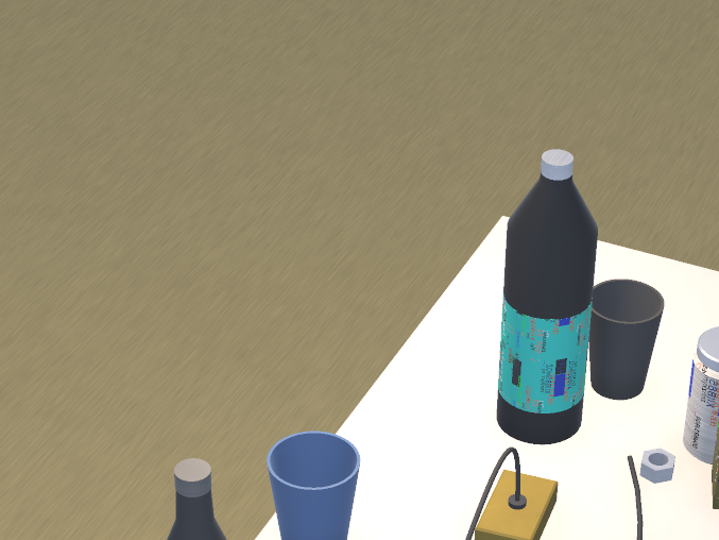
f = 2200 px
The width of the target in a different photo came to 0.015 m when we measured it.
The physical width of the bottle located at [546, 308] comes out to 0.09 m.
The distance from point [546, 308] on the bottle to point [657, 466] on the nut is 0.2 m.
